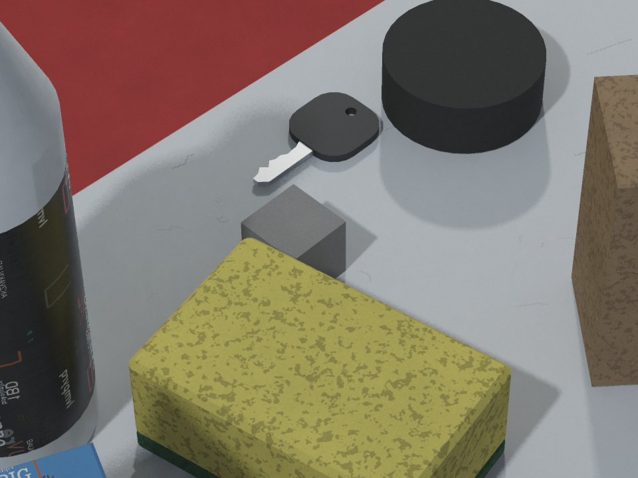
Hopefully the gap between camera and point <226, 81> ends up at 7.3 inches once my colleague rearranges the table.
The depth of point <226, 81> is 71.8 inches.
